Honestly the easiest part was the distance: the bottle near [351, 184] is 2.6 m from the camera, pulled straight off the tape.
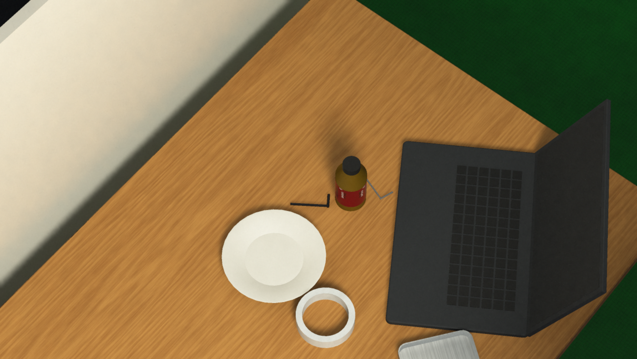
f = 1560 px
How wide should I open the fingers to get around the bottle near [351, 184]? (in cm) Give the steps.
Depth = 260.0 cm, as given
Edges: (335, 183), (366, 183)
Size in pixels = 366 - 335 = 31 px
True size = depth * size in pixels / focal length = 260.0 * 31 / 1560 = 5.2 cm
